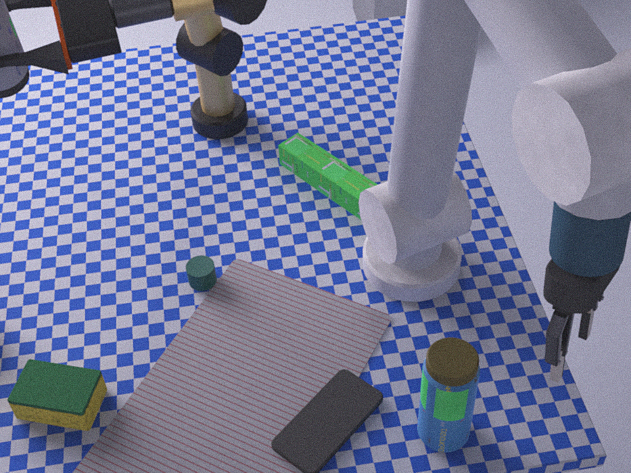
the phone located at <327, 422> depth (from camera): 1075 mm
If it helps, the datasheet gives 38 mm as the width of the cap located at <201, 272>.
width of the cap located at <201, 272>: 38 mm
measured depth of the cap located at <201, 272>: 1223 mm
